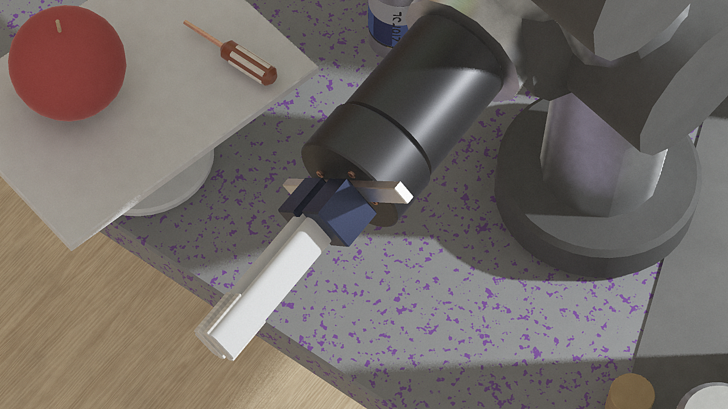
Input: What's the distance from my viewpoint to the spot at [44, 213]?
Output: Around 1.087 metres
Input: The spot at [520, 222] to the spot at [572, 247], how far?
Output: Around 0.04 metres
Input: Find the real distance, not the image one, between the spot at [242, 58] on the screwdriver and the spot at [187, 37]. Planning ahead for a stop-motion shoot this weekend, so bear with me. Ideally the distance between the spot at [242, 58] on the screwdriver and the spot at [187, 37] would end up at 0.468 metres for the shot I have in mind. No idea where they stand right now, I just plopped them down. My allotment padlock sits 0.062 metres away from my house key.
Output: Around 0.049 metres
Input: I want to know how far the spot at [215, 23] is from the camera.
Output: Around 1.166 metres
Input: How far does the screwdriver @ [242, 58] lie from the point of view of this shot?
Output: Around 1.134 metres
